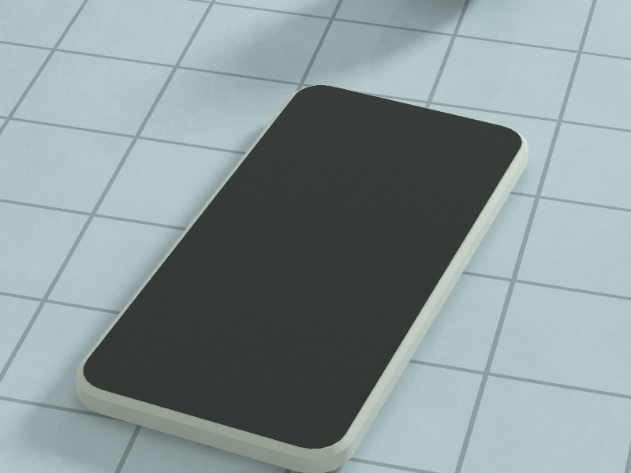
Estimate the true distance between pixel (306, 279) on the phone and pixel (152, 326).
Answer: 4.5 centimeters
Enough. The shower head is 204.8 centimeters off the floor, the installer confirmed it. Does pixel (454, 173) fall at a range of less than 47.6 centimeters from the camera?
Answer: Nope
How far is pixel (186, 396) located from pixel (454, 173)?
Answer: 12.3 centimeters
